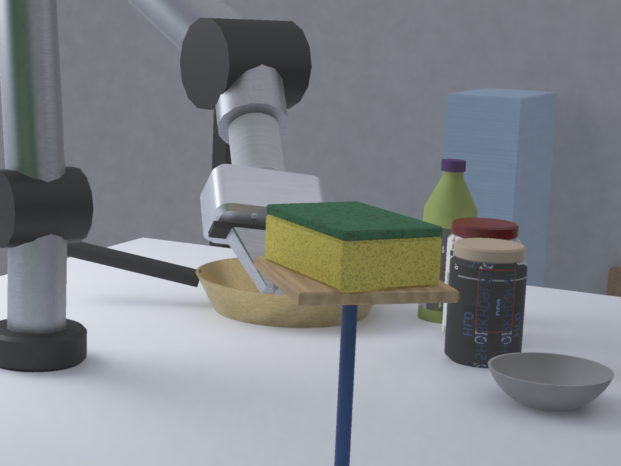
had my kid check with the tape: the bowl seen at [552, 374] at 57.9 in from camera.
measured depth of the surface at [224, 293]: 67.4 in
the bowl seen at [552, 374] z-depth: 57.9 in
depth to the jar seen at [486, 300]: 60.3 in
